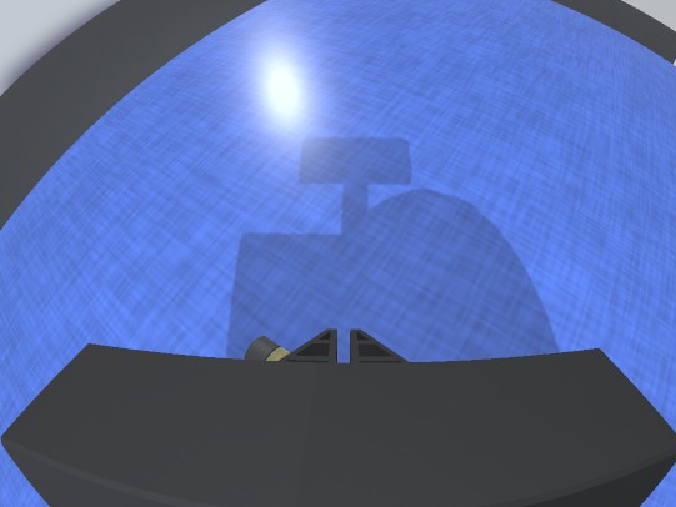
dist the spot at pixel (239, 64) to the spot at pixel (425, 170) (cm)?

23.6 cm

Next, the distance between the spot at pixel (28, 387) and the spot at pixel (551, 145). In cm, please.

44.7 cm

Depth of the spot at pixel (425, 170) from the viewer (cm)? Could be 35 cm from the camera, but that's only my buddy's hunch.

23.2 cm

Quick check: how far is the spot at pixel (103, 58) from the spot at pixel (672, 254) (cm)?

303.7 cm

